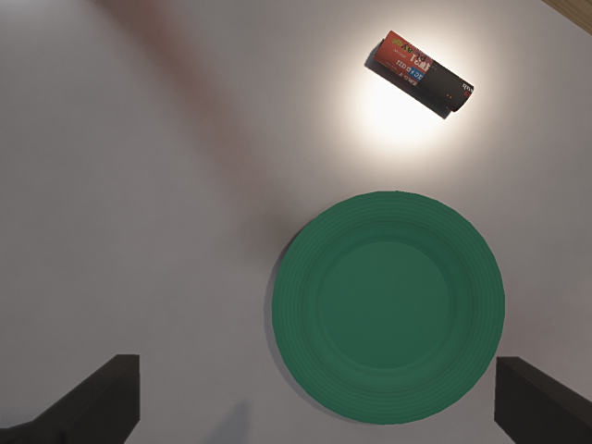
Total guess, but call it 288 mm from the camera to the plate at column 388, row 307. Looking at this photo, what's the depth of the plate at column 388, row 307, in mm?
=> 300 mm
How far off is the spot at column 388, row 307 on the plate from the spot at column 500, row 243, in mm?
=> 97 mm
